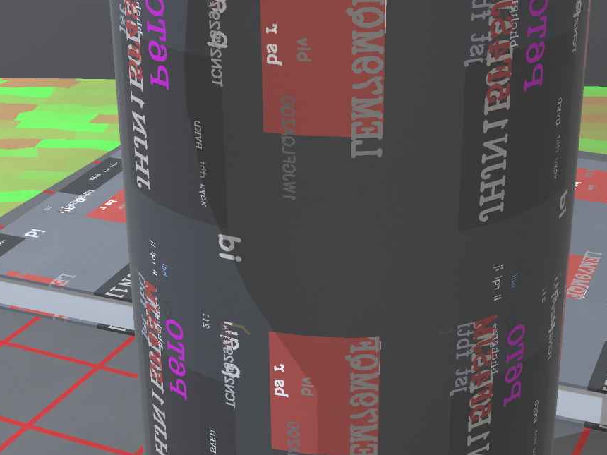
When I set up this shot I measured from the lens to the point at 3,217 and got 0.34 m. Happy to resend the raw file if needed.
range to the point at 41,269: 0.29 m.
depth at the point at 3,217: 0.34 m.
